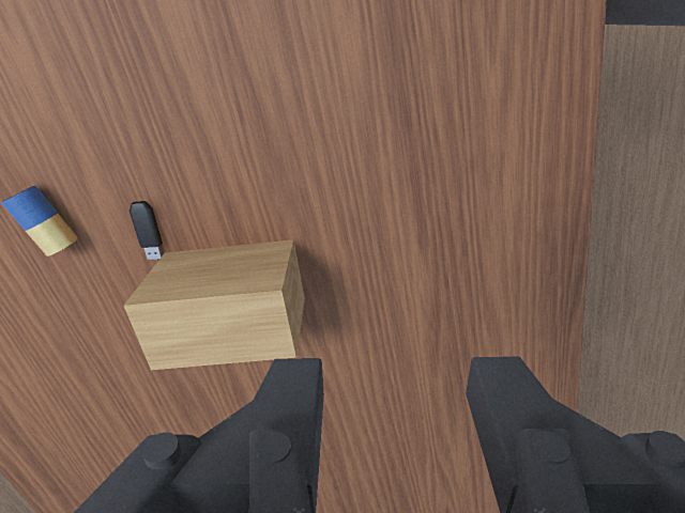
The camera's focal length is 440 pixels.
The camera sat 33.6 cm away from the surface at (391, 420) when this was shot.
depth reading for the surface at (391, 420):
33.6 cm.
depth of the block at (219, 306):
21.9 cm.
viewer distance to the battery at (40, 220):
24.1 cm.
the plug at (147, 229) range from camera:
25.4 cm.
